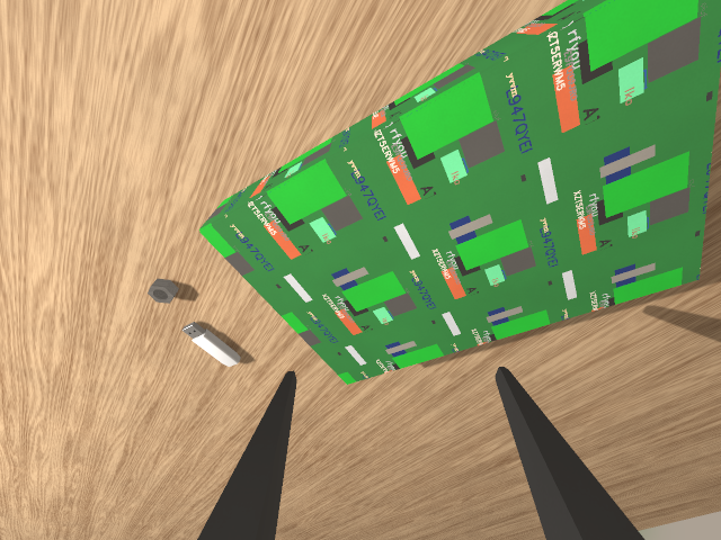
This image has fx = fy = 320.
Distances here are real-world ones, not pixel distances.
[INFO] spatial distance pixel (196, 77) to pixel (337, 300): 13.6 centimetres
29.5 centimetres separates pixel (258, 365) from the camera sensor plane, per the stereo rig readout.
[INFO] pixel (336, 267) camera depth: 18 centimetres
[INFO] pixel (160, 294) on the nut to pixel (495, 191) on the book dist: 23.5 centimetres
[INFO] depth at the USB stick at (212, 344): 26.6 centimetres
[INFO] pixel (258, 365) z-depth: 29.5 centimetres
